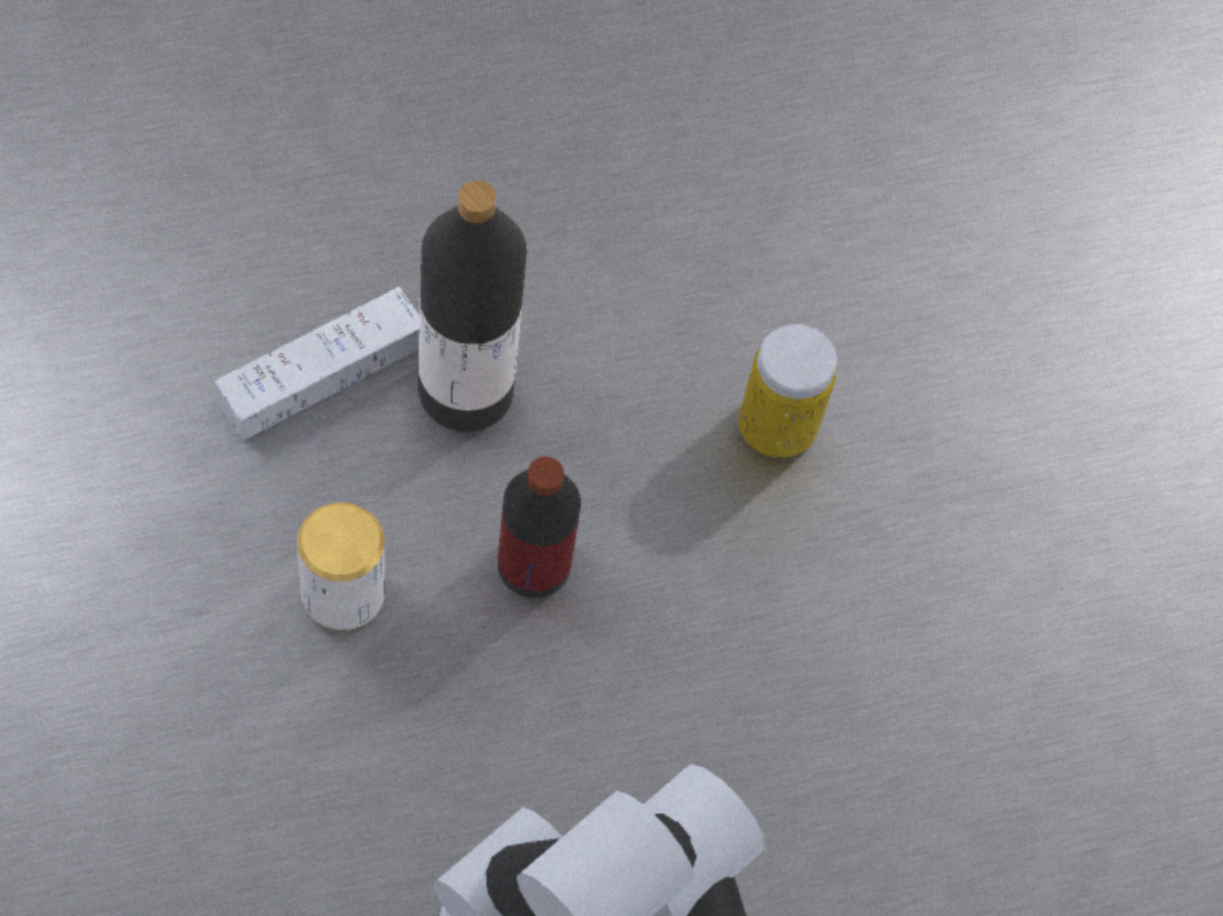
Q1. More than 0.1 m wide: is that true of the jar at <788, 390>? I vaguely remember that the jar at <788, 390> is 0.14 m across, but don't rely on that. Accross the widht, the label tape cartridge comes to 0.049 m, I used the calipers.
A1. No.

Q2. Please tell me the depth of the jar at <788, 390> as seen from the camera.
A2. Approximately 2.12 m.

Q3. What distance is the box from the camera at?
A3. Approximately 2.21 m.

